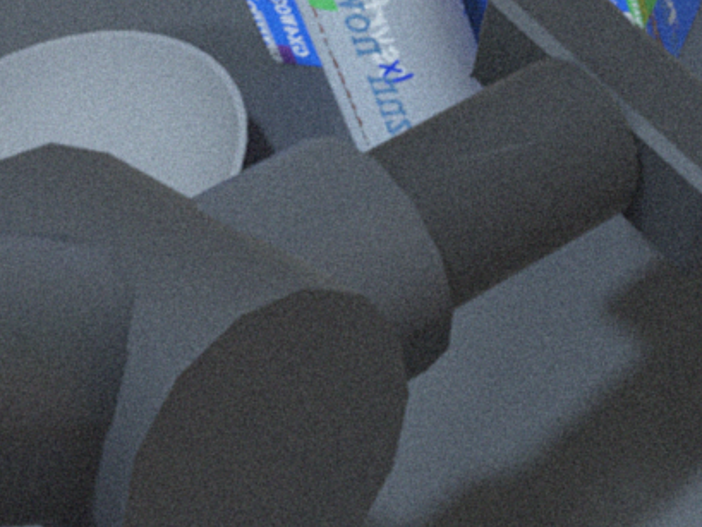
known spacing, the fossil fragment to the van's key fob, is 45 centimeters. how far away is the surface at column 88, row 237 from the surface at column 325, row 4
Roughly 25.7 centimeters.

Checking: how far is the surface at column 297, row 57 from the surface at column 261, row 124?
~3.3 centimeters

